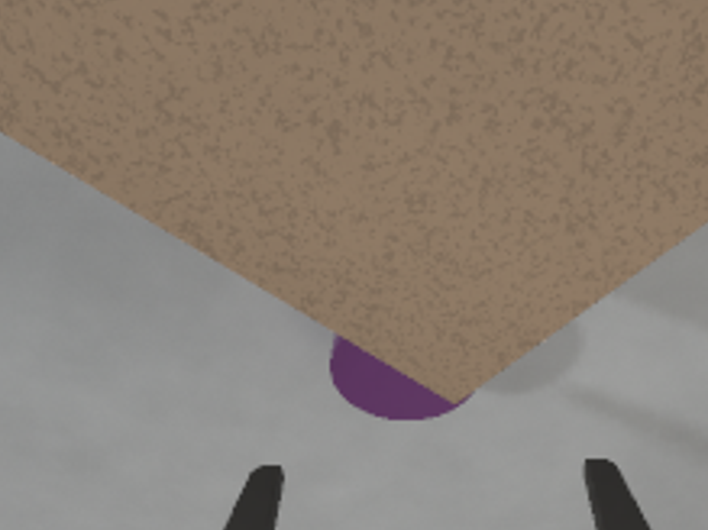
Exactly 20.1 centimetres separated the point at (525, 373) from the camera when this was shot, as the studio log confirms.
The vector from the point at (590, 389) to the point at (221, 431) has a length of 13.3 centimetres.
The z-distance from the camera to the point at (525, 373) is 20.1 centimetres.
